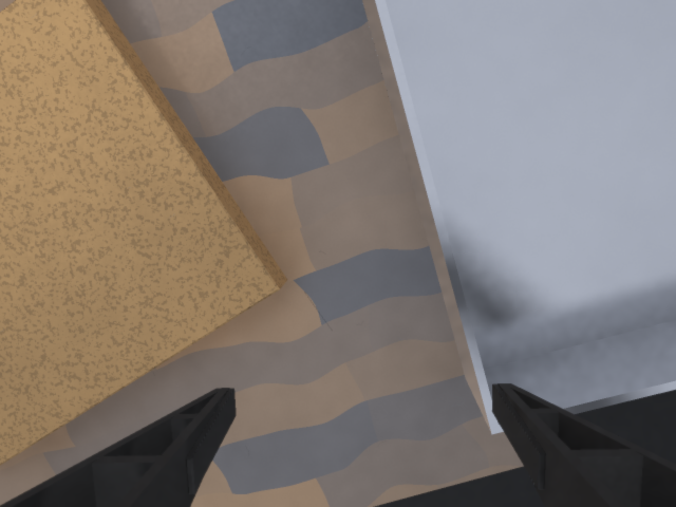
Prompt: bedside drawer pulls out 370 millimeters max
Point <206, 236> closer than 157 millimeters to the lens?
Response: nope

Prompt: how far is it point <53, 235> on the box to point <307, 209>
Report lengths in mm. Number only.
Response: 117

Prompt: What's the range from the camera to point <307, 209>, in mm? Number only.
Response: 237

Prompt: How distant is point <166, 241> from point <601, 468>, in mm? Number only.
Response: 188

